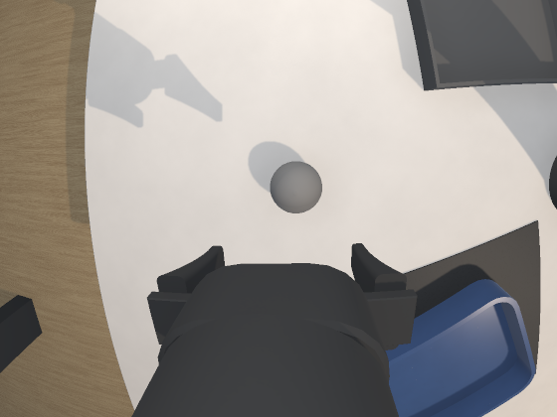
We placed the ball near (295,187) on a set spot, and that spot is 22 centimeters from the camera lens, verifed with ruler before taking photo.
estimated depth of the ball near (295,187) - 22 centimeters.
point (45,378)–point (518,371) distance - 183 centimeters.
